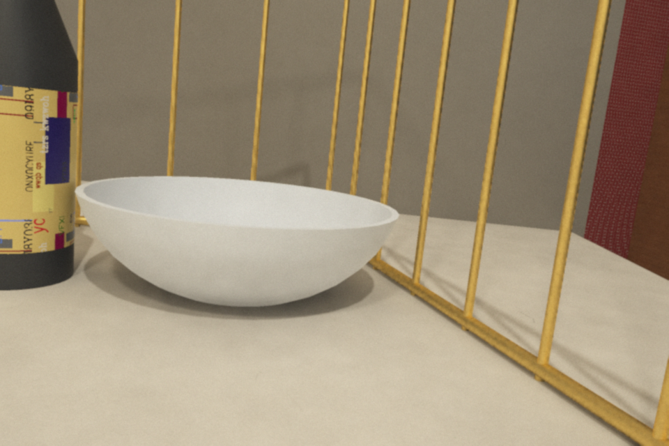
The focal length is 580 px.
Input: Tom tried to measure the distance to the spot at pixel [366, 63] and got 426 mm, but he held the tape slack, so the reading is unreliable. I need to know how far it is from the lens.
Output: 345 mm
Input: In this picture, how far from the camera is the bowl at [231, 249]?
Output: 197 mm
